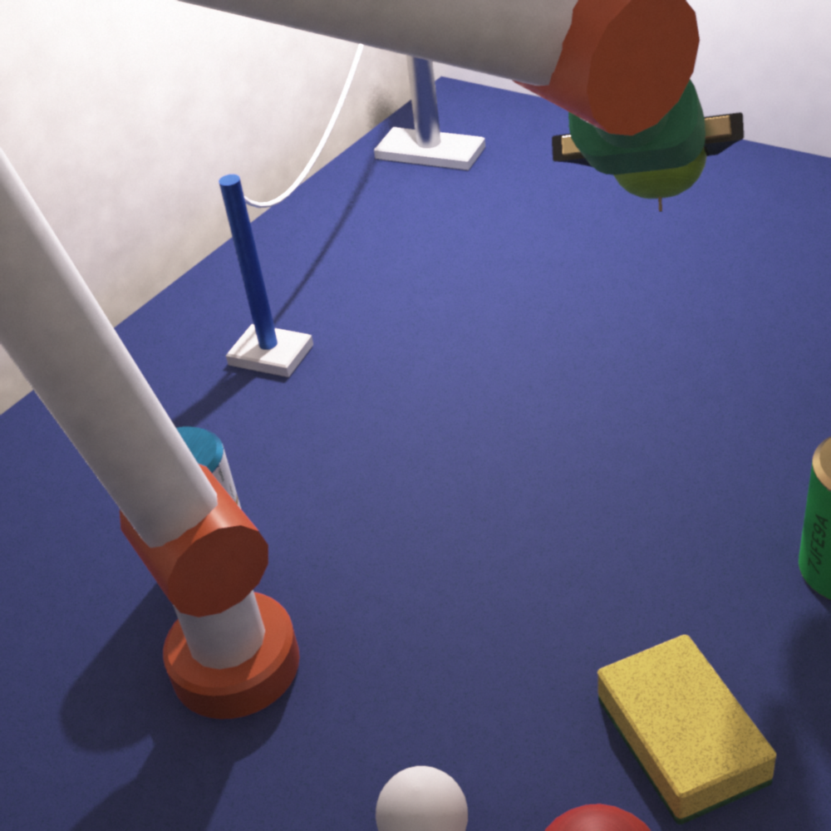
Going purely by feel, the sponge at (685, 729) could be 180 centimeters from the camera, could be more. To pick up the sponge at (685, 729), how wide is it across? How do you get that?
Depth ≈ 78.9 cm
Endpoints: (635, 758), (733, 696)
Size in the image = sqrt((733 - 635)^2 + (758 - 696)^2) = 116 px
Focal length ≈ 1230 px
Physical size = depth * size in the image / focal length = 78.9 * 116 / 1230 = 7.4 cm
